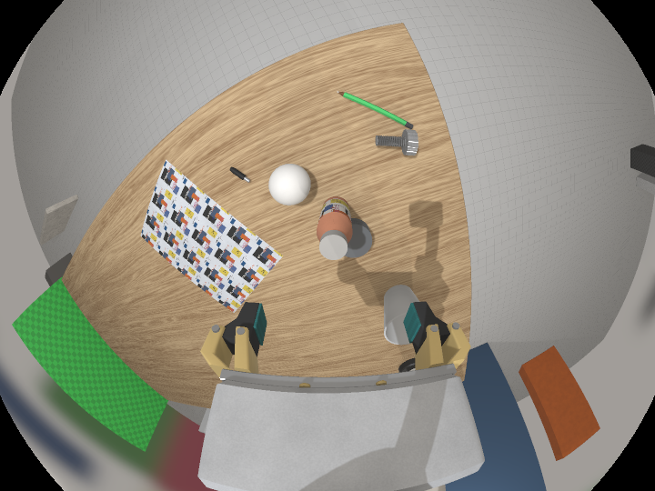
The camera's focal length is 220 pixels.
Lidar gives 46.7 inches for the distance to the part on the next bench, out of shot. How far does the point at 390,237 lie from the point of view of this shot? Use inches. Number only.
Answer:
14.6
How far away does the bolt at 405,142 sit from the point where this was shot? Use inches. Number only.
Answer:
10.9
